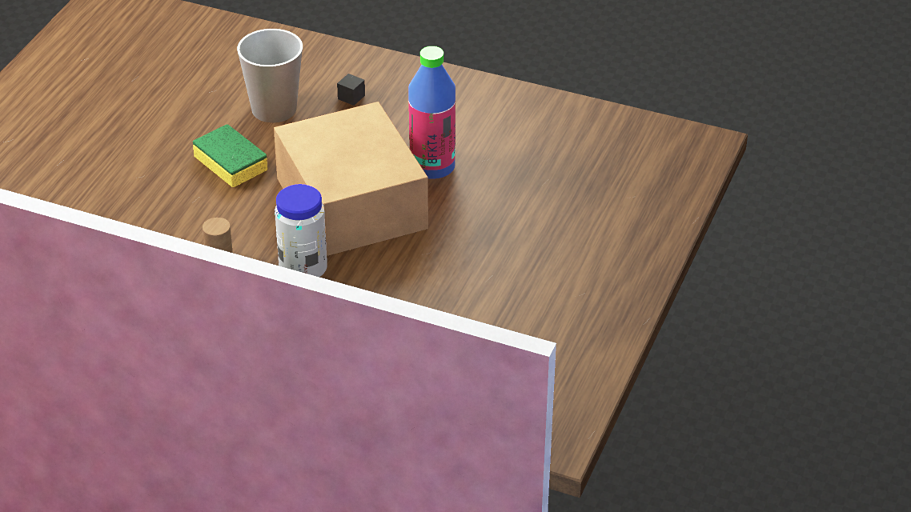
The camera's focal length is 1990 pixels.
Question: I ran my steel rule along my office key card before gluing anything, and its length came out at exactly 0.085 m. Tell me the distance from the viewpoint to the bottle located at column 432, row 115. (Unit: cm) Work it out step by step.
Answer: True size ≈ 6.0 cm
Endpoints: (409, 112), (455, 112)
Size in the image = 455 − 409 = 46 px
Distance from the camera = focal length × true size ÷ size in the image = 1990 × 6.0 ÷ 46 = 259.6 cm
